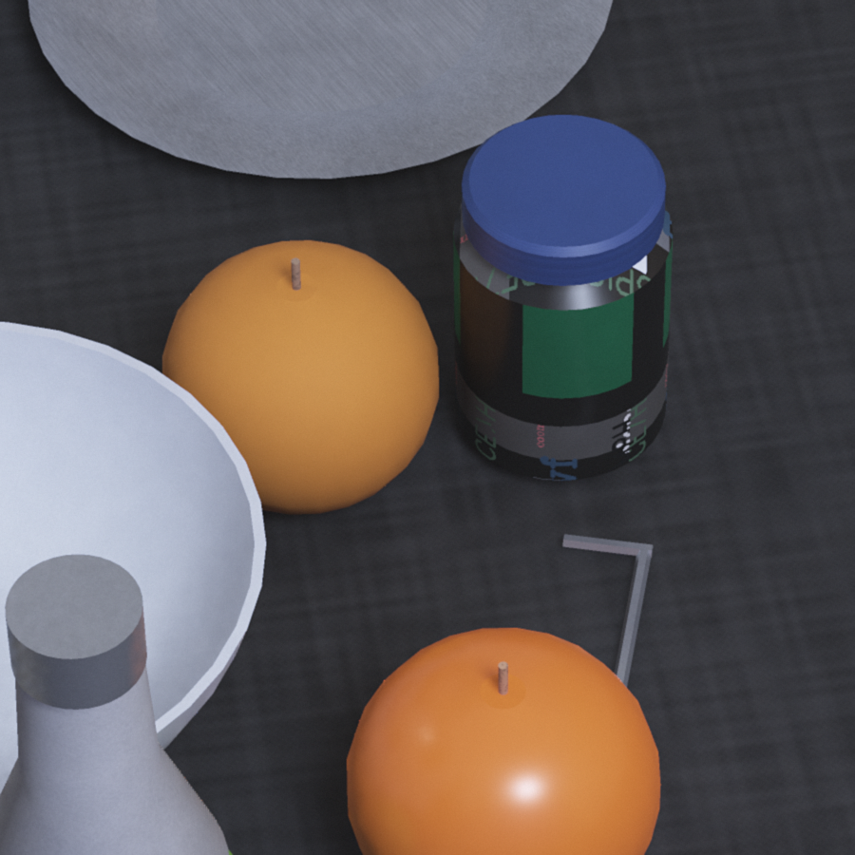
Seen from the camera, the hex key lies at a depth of 1.34 meters.
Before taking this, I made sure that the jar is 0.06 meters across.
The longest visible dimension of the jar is 0.11 meters.
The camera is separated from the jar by 1.32 meters.
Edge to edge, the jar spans 0.06 meters.
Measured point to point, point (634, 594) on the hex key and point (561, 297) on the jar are 0.09 meters apart.
